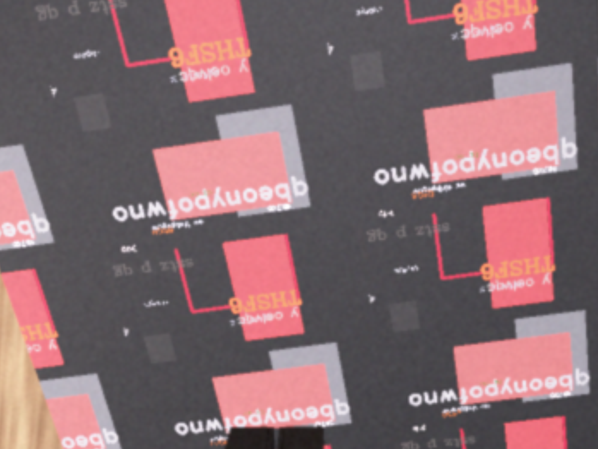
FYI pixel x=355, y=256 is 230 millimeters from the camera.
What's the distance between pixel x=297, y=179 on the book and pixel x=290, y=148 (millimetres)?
roughly 9 millimeters
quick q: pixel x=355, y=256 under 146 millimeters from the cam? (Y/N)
N
